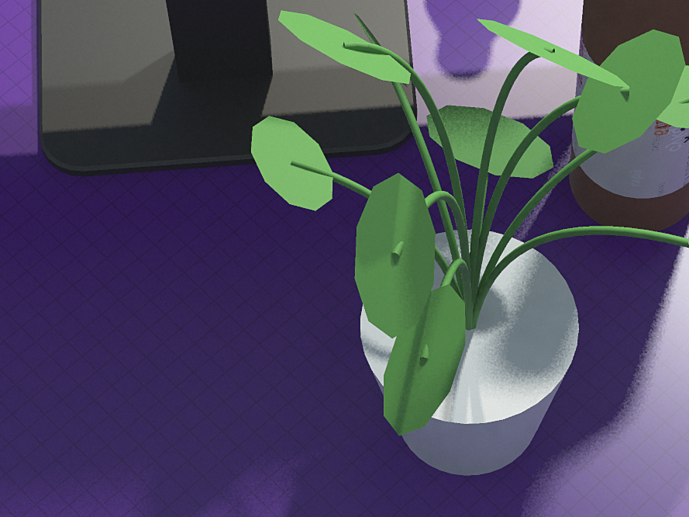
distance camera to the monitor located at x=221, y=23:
1.44 m
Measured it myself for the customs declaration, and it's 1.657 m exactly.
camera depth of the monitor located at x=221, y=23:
1.657 m
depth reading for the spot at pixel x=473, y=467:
1.563 m
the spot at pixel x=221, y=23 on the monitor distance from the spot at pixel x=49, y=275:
0.199 m
